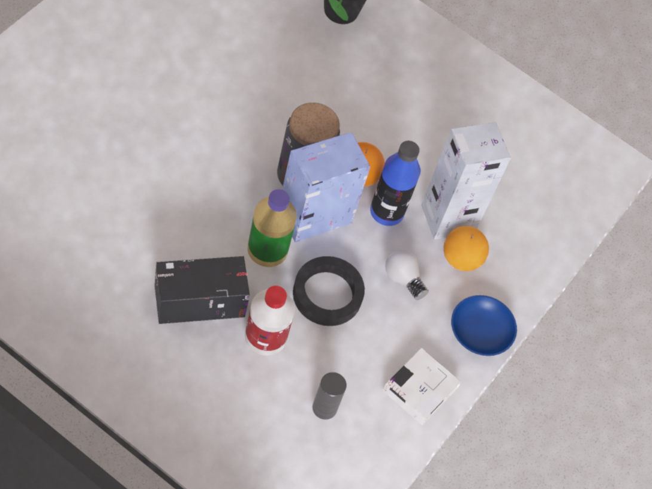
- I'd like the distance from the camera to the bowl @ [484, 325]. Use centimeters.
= 206
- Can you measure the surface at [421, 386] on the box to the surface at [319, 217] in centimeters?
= 30
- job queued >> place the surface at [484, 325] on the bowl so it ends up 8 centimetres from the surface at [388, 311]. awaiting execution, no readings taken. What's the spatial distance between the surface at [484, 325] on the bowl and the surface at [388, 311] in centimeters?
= 15
